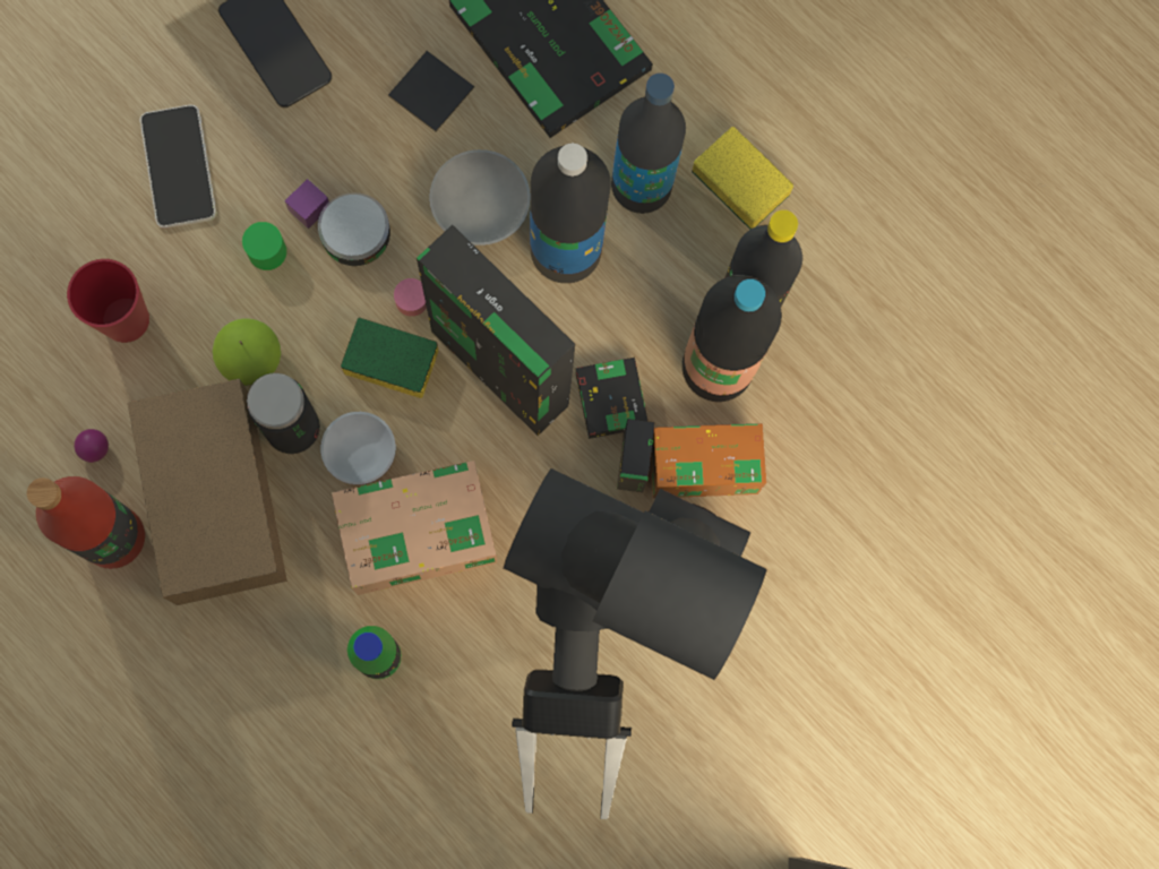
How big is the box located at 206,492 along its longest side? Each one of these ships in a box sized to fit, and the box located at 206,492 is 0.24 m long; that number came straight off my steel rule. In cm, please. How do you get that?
Physical span = 24.0 cm (given)
So the length is 24.0 cm.
